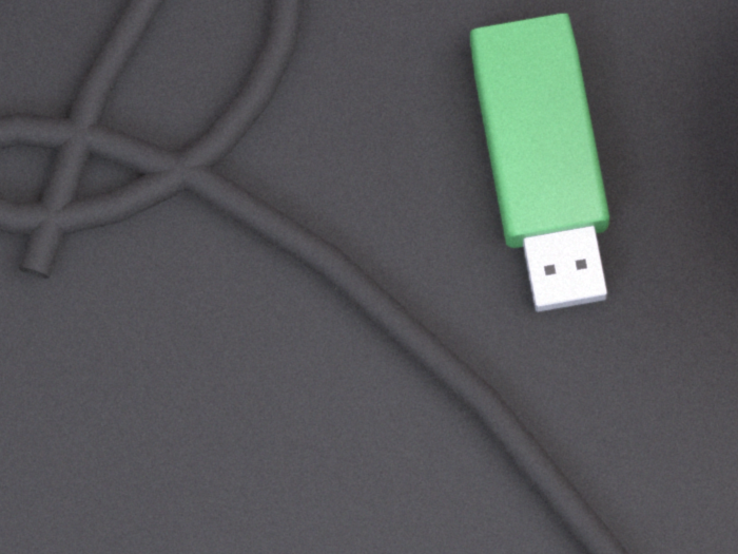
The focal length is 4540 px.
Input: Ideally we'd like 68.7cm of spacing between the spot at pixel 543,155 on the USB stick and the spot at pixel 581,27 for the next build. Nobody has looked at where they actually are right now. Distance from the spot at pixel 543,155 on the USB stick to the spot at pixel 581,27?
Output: 2.8cm
